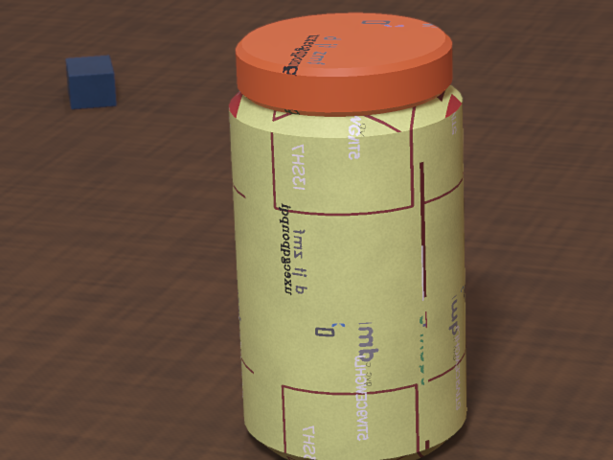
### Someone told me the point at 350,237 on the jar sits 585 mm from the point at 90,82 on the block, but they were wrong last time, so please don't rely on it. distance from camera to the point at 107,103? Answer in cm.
113.4

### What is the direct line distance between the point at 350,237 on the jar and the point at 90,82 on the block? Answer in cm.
42.7

